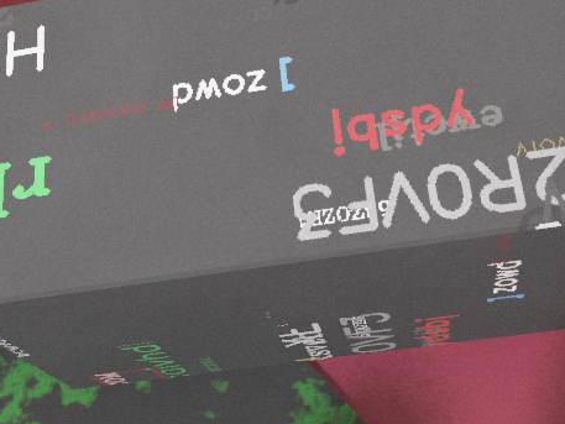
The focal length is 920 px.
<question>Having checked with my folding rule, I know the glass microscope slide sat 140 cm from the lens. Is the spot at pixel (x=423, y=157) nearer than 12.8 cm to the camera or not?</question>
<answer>no</answer>
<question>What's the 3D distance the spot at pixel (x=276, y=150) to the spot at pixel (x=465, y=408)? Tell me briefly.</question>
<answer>Close to 9.1 cm.</answer>
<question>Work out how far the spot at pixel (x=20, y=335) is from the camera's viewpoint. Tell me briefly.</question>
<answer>19.7 cm or so.</answer>
